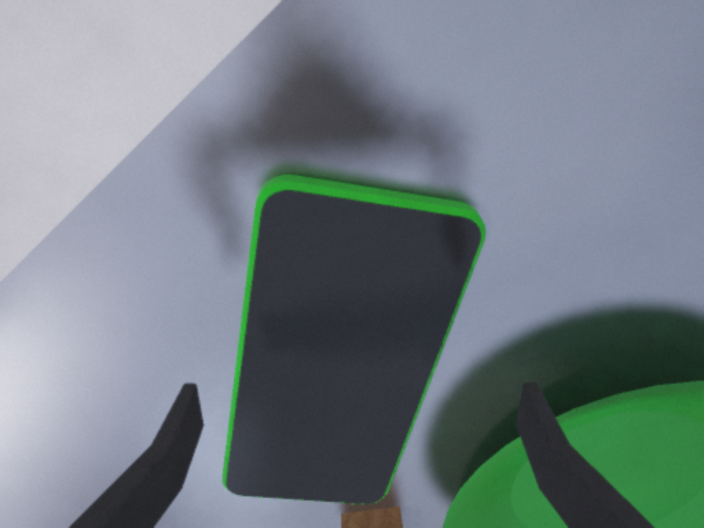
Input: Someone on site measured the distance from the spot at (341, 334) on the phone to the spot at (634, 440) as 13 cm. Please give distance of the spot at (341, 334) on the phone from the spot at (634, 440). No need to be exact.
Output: 13 cm
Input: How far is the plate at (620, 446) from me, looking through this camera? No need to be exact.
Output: 22 cm
